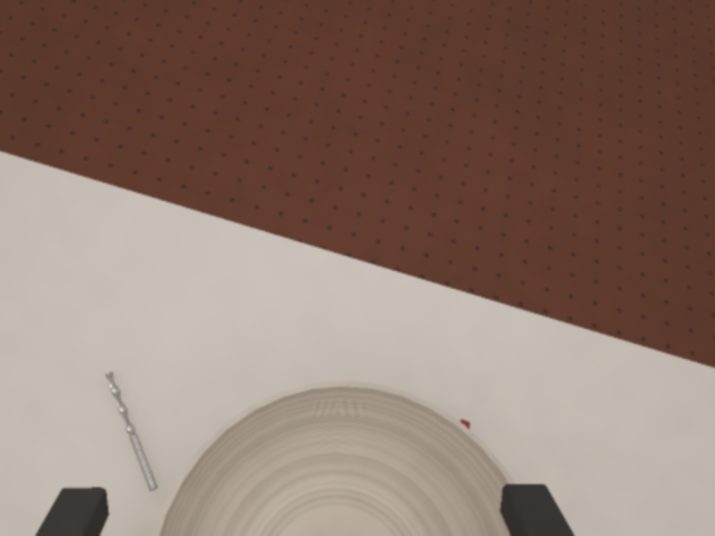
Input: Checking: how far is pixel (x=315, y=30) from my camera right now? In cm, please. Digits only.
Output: 52.6
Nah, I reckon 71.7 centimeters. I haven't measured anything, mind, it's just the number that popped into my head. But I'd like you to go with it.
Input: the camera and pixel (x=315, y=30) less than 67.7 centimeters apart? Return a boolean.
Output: True
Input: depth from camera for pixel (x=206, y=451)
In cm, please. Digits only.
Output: 30.4
